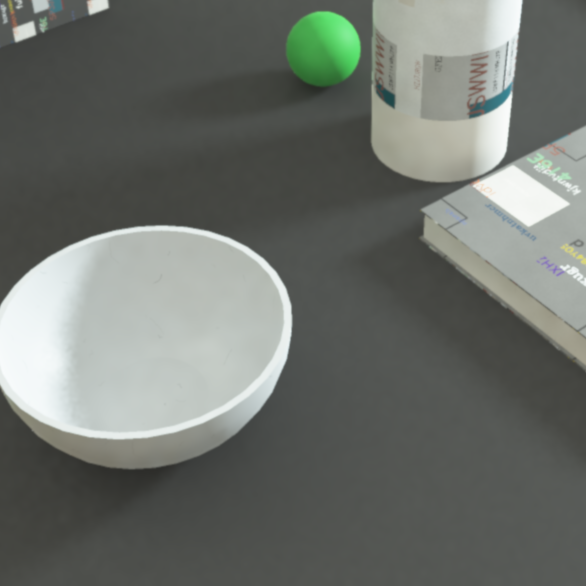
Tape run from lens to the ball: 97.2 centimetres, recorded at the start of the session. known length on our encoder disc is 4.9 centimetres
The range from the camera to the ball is 97.2 centimetres.
